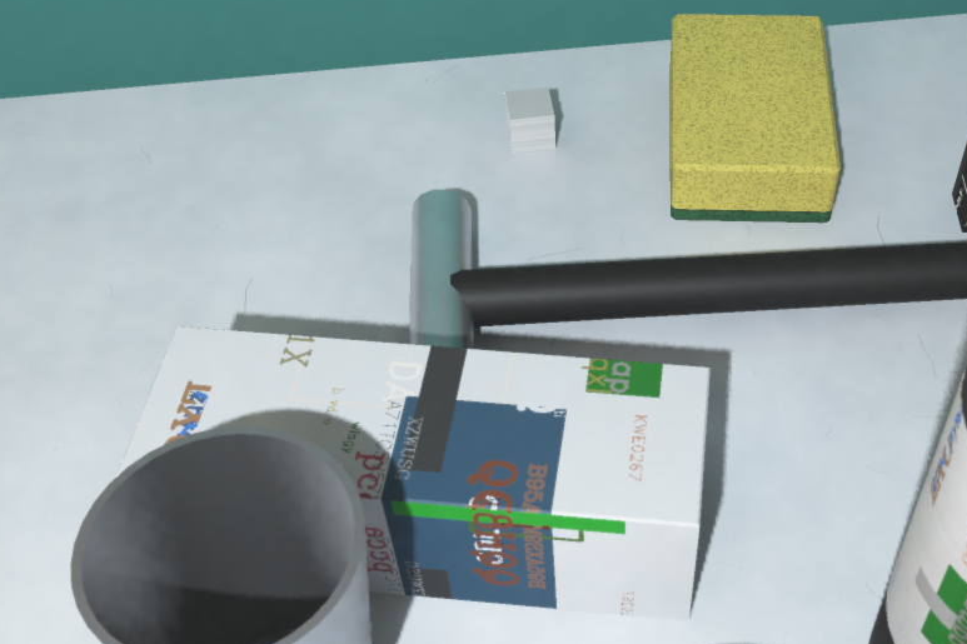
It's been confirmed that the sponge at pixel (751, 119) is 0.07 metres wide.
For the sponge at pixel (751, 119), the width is 0.07 metres.
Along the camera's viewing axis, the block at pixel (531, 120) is 0.57 metres out.
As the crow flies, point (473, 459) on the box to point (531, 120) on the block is 0.22 metres.
